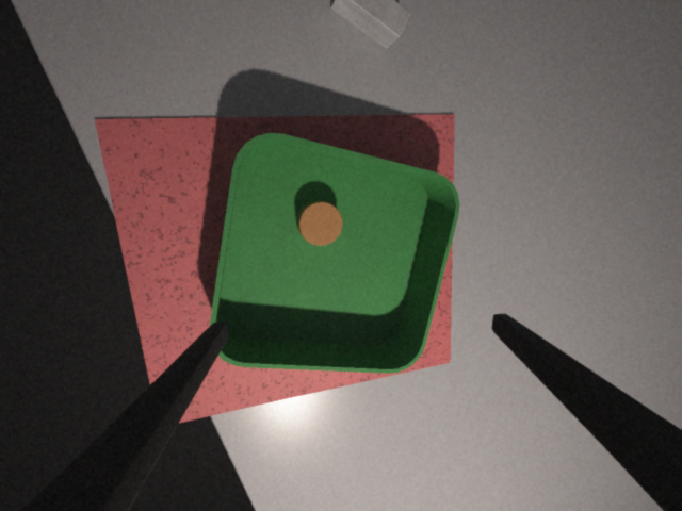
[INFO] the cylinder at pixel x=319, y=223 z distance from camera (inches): 14.7
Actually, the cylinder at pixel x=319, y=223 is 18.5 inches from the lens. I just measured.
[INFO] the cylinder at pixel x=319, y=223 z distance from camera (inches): 18.5
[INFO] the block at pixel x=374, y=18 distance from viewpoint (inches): 16.9
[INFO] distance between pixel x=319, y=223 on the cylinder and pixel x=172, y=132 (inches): 8.5
